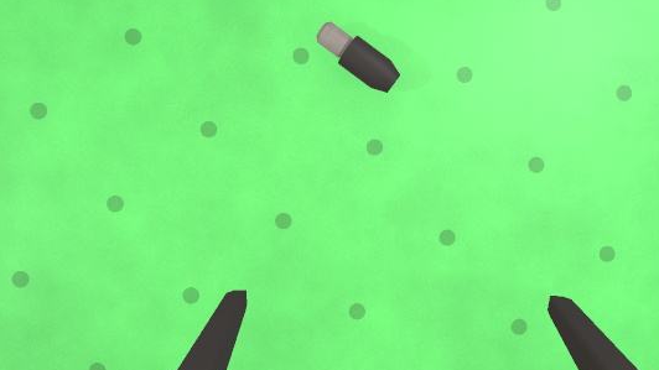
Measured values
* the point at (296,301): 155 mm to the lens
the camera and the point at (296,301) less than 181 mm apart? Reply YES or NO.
YES.
